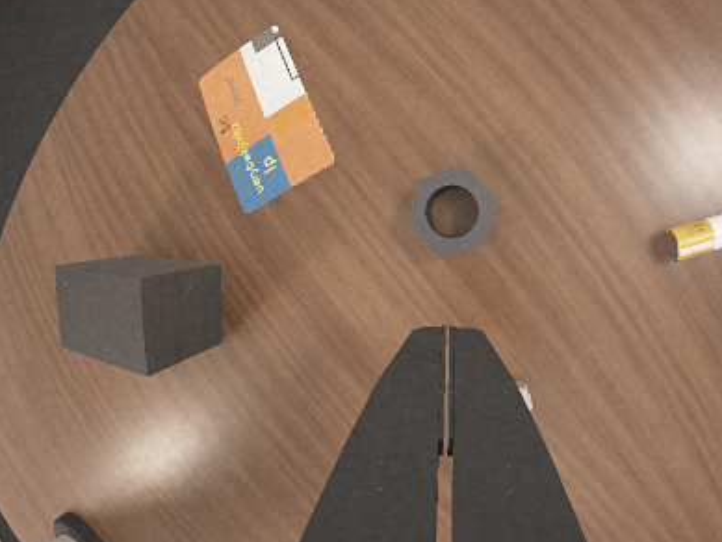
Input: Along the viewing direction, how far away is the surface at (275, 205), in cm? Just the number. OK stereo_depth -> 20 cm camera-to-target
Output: 20
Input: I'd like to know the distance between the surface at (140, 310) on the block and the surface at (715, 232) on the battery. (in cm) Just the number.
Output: 24.1
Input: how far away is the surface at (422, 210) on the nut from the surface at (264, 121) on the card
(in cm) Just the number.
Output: 9.6
